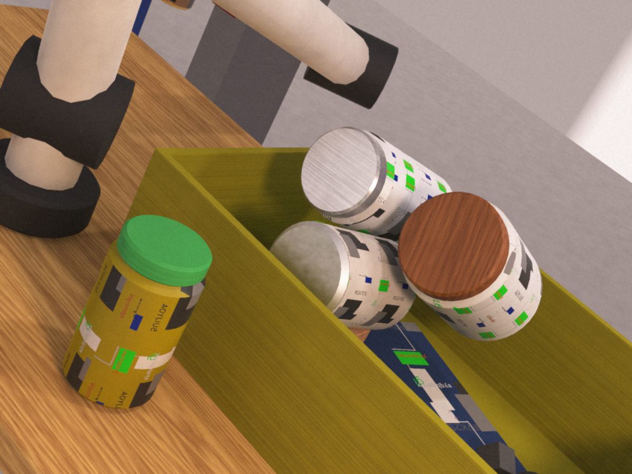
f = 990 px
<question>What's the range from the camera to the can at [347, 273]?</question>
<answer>27.2 inches.</answer>
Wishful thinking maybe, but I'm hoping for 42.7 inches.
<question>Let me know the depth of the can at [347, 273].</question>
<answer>27.2 inches.</answer>
